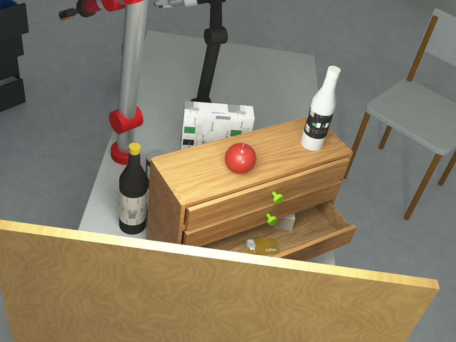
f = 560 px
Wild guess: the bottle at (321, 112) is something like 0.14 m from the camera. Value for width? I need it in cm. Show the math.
Depth ≈ 138.9 cm
Edge pixels: (311, 104), (333, 111)
Span in pixels = sqrt((333 - 311)^2 + (111 - 104)^2) = 23 px
Actual span = depth * span in pixels / focal length = 138.9 * 23 / 560 = 5.7 cm
